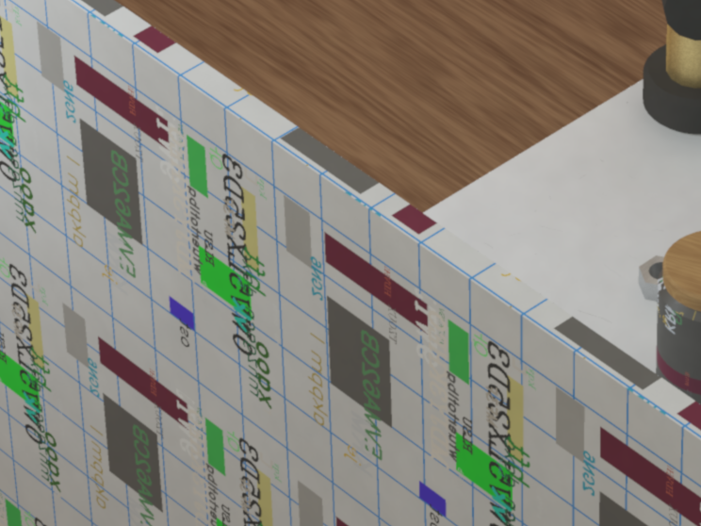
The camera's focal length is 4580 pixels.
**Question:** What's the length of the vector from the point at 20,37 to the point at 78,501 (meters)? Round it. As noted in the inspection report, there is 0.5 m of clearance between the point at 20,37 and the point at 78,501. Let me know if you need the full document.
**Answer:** 0.5

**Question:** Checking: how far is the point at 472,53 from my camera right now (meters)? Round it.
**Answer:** 6.2

